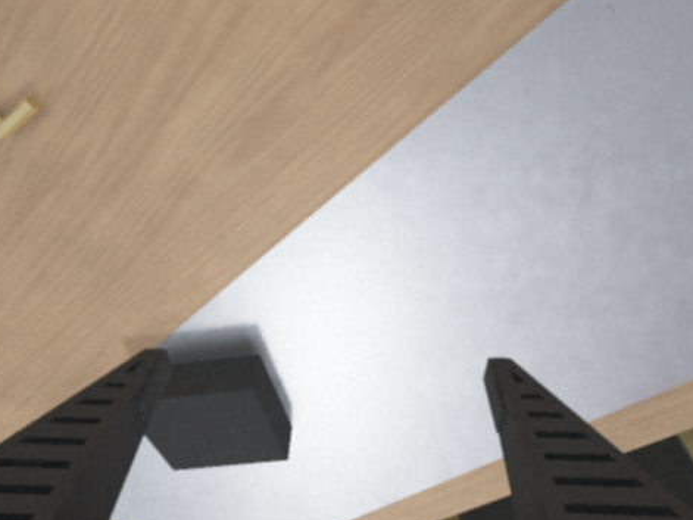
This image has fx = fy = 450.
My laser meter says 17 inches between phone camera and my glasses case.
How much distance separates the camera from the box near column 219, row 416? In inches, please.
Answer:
10.8
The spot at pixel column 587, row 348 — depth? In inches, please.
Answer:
10.7
